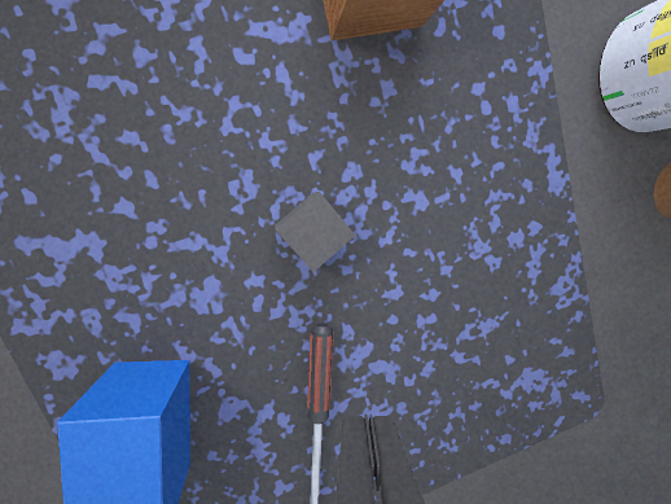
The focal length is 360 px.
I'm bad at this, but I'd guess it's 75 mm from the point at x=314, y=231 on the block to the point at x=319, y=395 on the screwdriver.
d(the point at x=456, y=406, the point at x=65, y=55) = 297 mm
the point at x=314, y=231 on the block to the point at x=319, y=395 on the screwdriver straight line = 99 mm
